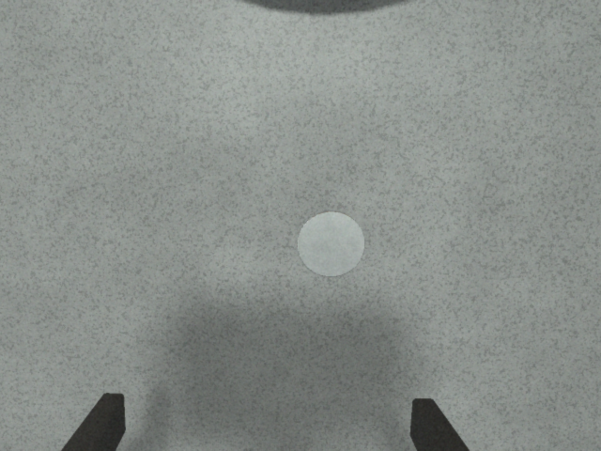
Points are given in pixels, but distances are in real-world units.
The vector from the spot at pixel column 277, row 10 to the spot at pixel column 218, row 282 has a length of 10 cm.
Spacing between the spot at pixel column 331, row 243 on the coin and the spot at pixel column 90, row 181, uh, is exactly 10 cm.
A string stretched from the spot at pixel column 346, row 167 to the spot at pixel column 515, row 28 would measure 8 cm.
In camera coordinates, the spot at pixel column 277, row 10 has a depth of 19 cm.
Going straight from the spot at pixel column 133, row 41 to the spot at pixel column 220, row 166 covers 6 cm.
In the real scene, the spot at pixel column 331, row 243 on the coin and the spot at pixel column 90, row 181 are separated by 10 cm, point to point.
